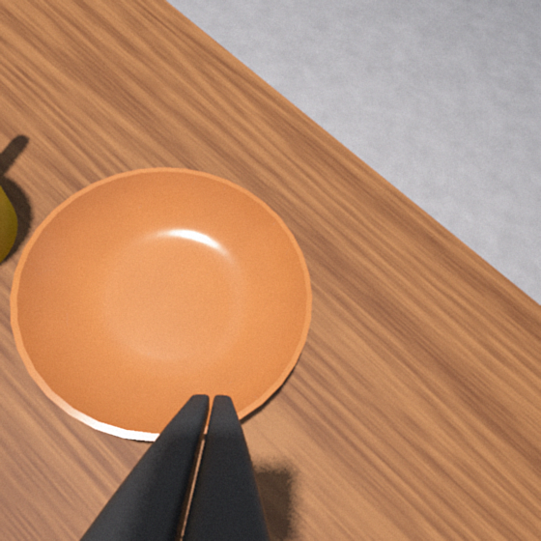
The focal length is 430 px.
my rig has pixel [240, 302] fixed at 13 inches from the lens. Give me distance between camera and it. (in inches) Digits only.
13
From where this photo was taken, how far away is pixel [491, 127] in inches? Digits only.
66.9
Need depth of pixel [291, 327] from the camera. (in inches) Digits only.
12
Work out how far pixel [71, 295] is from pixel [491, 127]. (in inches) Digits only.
71.5
